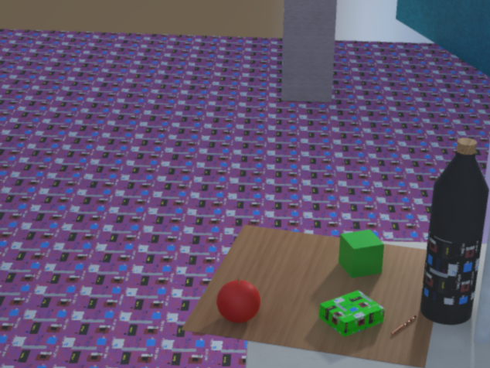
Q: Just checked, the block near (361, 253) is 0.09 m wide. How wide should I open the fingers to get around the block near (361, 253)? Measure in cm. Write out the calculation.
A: Real span = 9.0 cm (given)
So the width is 9.0 cm.
